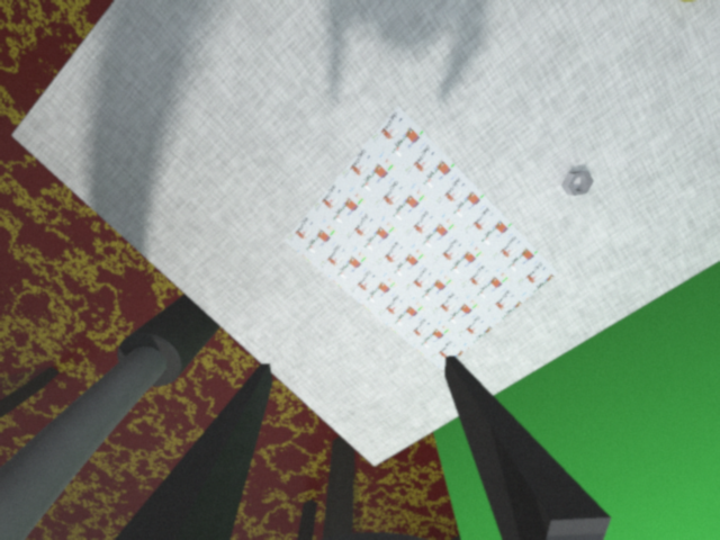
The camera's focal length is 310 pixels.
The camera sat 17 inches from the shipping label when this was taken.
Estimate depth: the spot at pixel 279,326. About 17.5 inches
